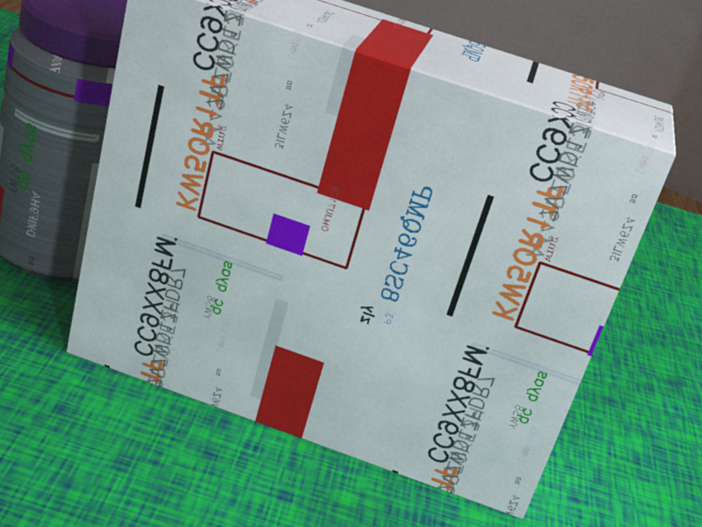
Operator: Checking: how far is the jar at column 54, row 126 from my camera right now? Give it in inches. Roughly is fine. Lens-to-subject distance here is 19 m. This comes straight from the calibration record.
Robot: That 19 m doesn't fit this picture. I'd estimate 19 inches.
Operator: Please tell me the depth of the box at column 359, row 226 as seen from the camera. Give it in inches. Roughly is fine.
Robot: ~17 inches
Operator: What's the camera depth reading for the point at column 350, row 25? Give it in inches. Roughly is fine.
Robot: ~17 inches
